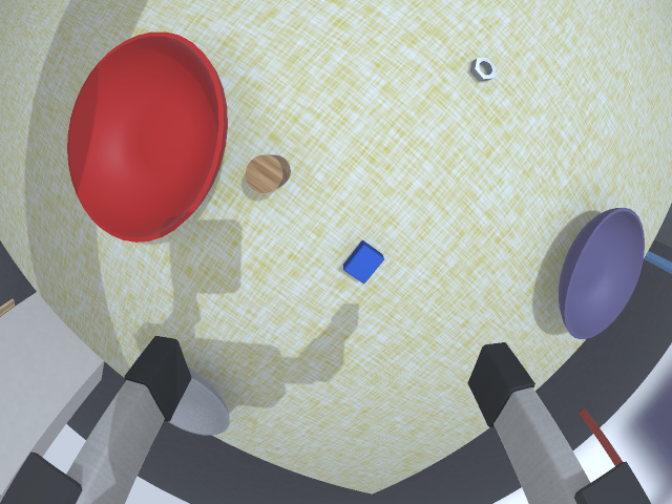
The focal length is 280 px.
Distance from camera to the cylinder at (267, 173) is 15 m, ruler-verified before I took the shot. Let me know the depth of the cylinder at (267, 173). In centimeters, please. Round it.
About 15 centimeters, going by the photo. Is 15 m a typo?

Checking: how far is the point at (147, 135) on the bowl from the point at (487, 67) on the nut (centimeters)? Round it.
25 centimeters

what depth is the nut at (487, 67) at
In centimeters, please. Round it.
15 centimeters

